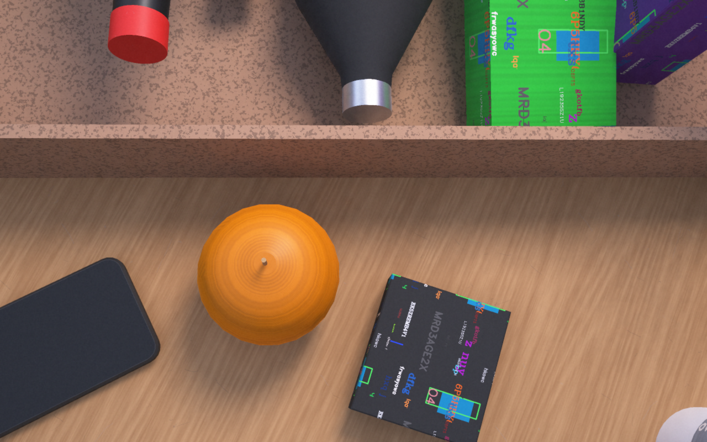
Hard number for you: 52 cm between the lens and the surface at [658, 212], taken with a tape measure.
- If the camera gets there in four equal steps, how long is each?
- 13 cm
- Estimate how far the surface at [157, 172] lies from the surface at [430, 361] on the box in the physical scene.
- 23 cm
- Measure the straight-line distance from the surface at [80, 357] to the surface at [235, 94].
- 21.5 cm
